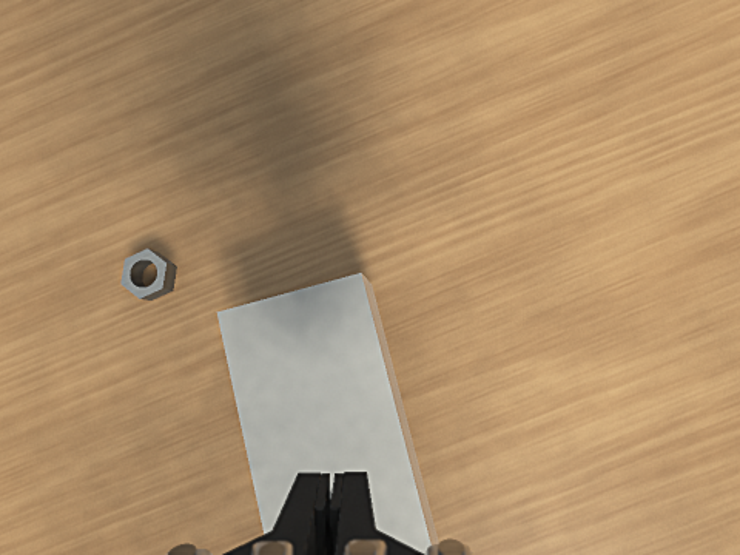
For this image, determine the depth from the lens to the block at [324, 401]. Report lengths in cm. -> 19.4
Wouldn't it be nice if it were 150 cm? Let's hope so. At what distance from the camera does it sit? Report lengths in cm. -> 19.4
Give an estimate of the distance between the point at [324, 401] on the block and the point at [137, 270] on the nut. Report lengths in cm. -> 11
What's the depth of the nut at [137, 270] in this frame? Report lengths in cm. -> 24.2
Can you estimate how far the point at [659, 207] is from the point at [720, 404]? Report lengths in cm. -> 8.4
